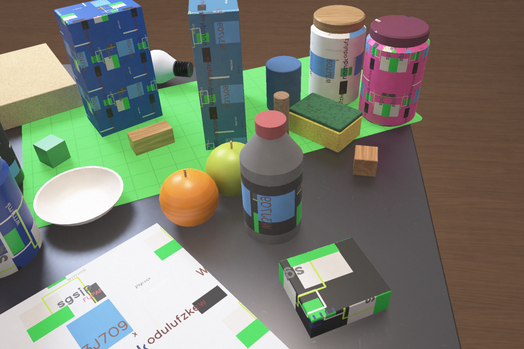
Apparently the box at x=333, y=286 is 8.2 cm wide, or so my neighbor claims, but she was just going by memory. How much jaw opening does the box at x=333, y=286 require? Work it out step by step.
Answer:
Depth ≈ 44.1 cm
Edge pixels: (291, 301), (374, 269)
Apparent size = sqrt((374 - 291)^2 + (301 - 269)^2) = 89 px
Focal length ≈ 470 px
Actual size = depth * apparent size / focal length = 44.1 * 89 / 470 = 8.4 cm
